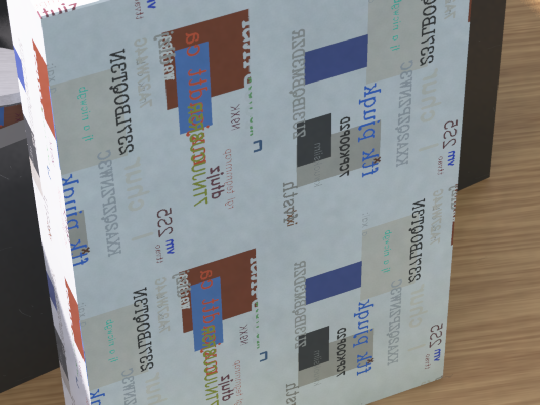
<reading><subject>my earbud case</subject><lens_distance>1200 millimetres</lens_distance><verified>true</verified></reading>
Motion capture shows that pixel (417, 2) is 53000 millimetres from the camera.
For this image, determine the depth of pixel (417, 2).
I think there's been a mix-up: it looks like 818 millimetres, not 53000 millimetres.
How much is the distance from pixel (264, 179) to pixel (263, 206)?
Approx. 17 millimetres
